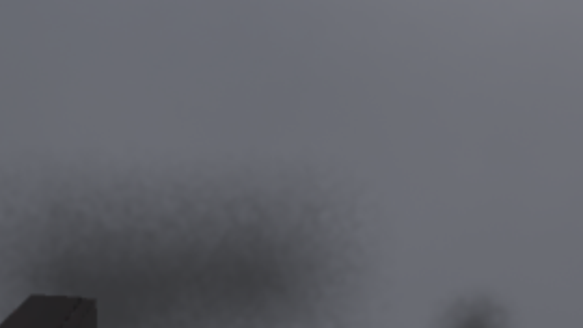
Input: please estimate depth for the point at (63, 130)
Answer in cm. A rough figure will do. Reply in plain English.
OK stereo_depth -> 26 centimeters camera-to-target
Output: Depth: 26 centimeters.
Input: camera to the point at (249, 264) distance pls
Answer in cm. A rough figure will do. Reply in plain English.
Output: The depth is 27 centimeters.
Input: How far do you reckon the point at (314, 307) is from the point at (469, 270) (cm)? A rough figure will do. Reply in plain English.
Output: I get 4 centimeters.
